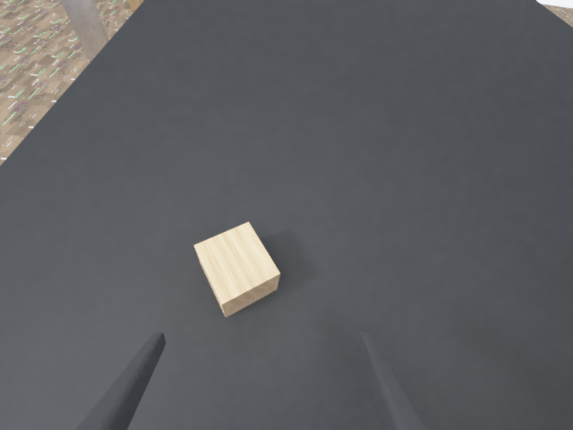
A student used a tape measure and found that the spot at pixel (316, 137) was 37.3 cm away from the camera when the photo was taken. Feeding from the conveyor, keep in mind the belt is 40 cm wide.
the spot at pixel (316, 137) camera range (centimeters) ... 37.3
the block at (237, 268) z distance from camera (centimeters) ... 21.5
